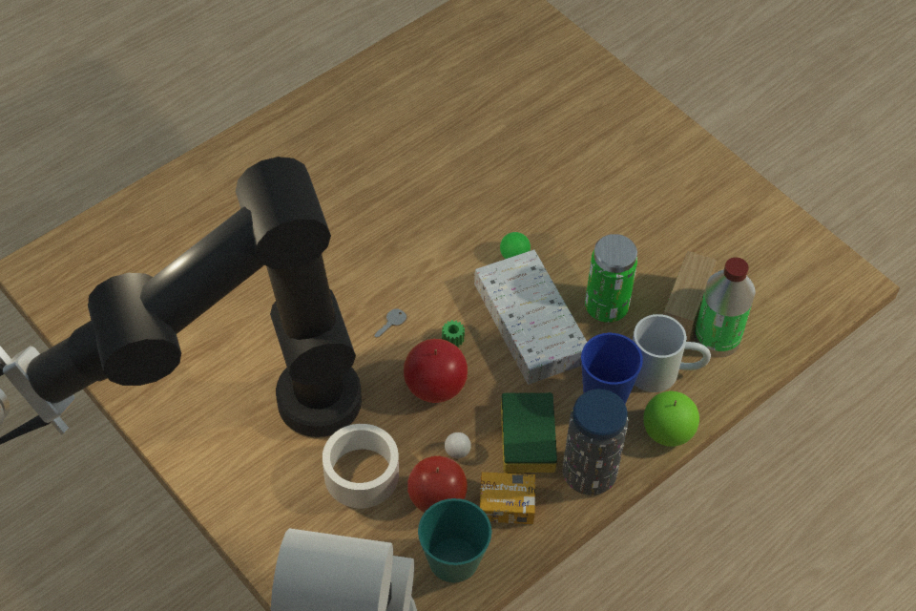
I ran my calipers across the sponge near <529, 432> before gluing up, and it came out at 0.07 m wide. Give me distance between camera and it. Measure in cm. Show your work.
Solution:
True size = 7.0 cm (your figure)
Opposite edges: (501, 433), (554, 431)
Size in the image = √((554 - 501)² + (433 - 431)²) = 53 px
Focal length ≈ 1540 px
Distance from the camera = focal length · true size / size in the image = 1540 · 7.0 / 53 = 203.4 cm
